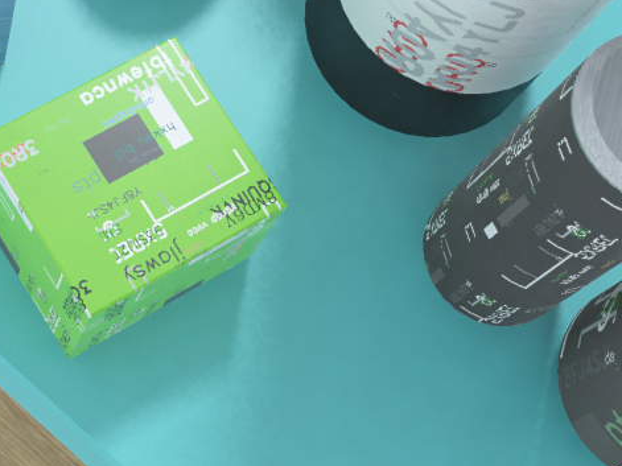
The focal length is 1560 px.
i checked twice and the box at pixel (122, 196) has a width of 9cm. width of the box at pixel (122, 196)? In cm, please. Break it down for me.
Actual span ≈ 9.0 cm (your figure)
So the width is 9.0 cm.
